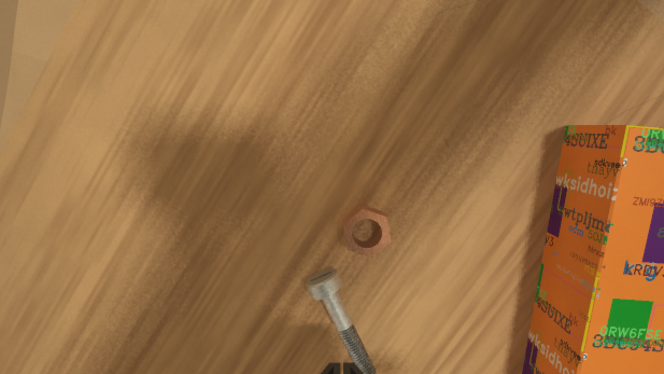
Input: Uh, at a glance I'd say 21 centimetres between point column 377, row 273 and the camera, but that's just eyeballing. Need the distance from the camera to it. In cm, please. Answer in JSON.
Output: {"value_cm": 17.7}
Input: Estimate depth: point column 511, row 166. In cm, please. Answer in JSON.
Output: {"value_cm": 17}
